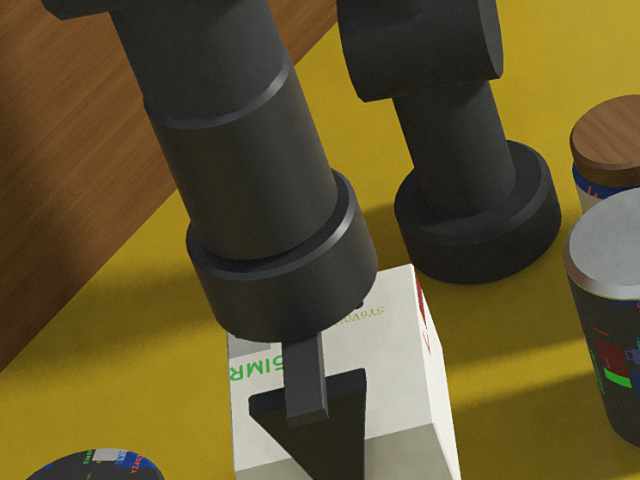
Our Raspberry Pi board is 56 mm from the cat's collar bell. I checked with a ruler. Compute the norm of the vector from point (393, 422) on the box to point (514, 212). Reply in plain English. Measured in 3D, the distance from point (393, 422) on the box to point (514, 212) is 409 mm.
